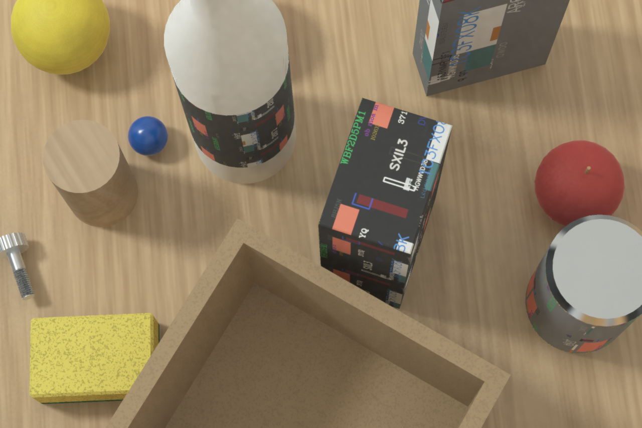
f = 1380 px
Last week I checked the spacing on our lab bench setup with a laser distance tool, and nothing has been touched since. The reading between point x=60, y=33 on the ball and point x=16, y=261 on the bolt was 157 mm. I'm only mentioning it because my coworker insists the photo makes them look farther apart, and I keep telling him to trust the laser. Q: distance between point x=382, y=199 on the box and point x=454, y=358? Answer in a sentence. Measured point to point, point x=382, y=199 on the box and point x=454, y=358 are 105 mm apart.
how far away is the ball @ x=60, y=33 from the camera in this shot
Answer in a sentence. Along the camera's viewing axis, the ball @ x=60, y=33 is 929 mm out.
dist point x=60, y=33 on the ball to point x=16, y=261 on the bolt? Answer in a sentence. The distance from point x=60, y=33 on the ball to point x=16, y=261 on the bolt is 157 mm.
